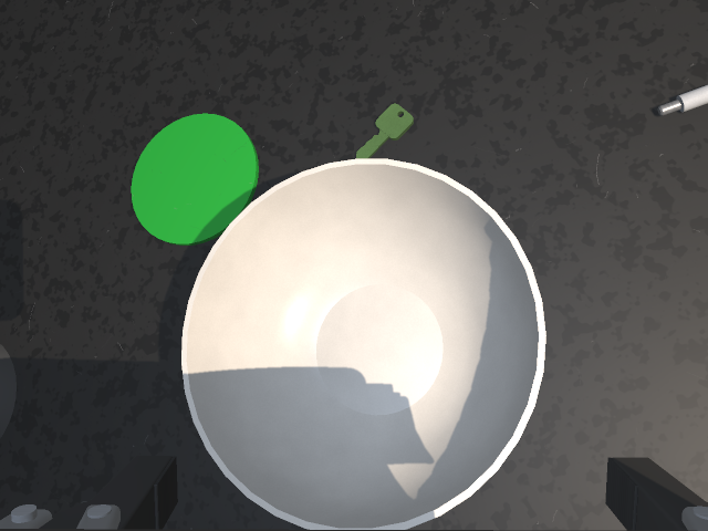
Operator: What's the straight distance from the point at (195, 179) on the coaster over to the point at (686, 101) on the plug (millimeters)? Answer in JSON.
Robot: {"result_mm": 292}
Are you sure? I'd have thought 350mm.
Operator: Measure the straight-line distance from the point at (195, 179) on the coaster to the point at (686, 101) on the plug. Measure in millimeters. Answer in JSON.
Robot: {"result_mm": 292}
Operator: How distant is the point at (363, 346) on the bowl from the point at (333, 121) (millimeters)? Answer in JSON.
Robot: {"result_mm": 146}
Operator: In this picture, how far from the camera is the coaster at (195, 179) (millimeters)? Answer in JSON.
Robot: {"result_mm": 406}
